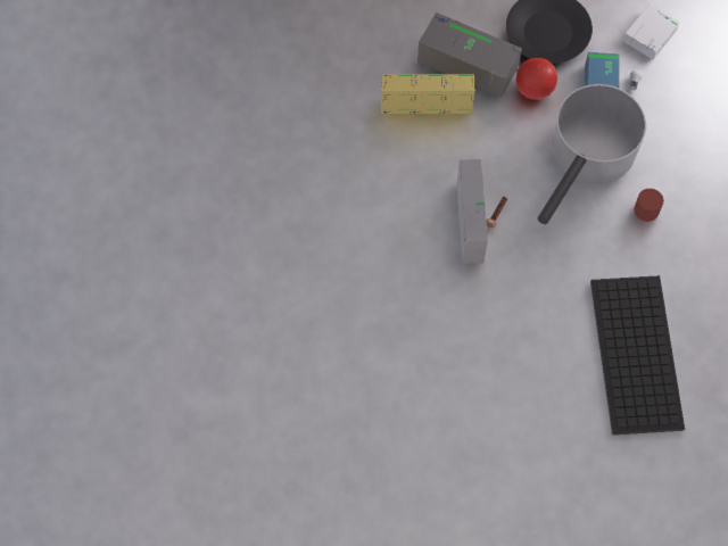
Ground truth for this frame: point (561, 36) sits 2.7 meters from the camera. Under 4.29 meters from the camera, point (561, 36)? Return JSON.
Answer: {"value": true}
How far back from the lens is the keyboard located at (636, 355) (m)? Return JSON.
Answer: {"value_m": 2.43}
